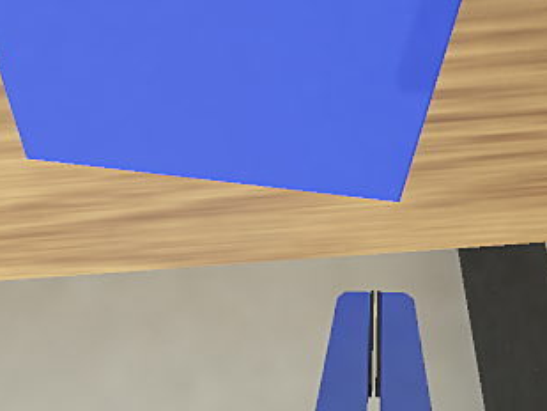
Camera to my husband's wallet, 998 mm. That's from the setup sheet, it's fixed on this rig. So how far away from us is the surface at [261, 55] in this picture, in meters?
0.114 m

